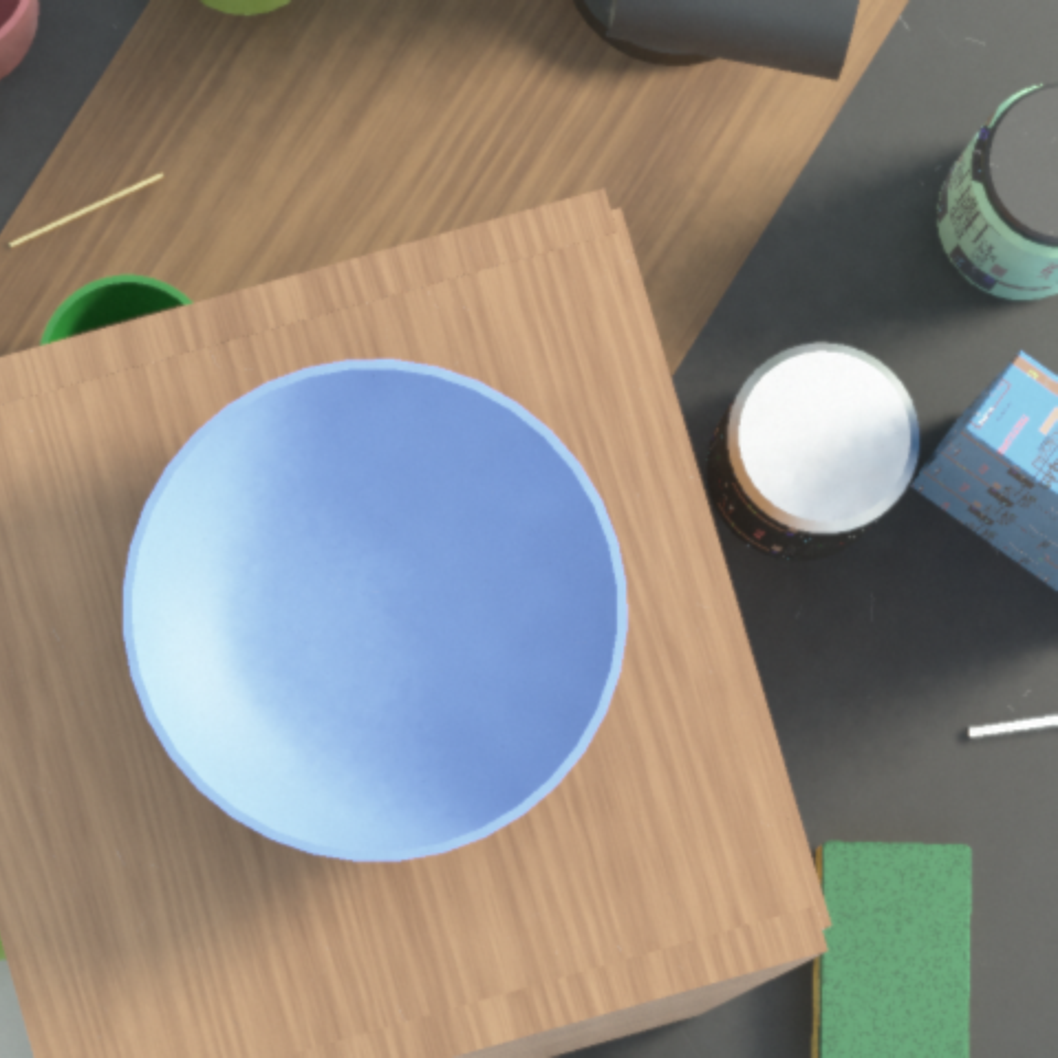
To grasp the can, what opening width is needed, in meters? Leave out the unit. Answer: 0.07
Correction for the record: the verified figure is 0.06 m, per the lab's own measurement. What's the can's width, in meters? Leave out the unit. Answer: 0.06
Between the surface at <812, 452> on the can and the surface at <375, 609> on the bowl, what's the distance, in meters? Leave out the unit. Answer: 0.37
